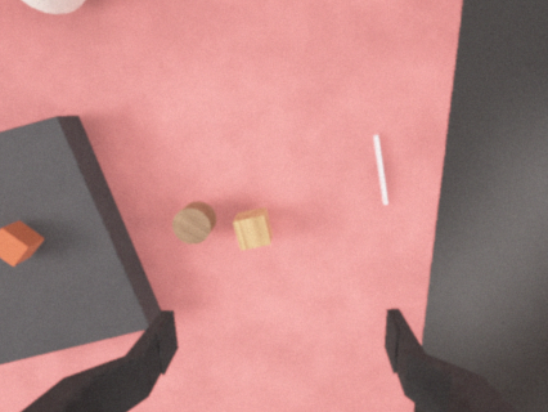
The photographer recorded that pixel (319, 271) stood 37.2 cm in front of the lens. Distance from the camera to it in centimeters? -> 37.2 cm
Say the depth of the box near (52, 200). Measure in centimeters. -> approx. 33.4 cm
